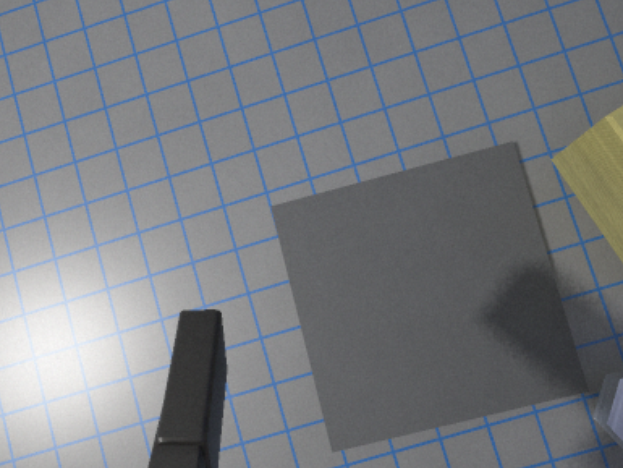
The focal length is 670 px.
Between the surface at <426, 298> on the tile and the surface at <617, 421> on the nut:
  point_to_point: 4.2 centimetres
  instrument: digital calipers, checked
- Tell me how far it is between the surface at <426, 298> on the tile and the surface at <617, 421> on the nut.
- Using the given value, 4.2 centimetres.
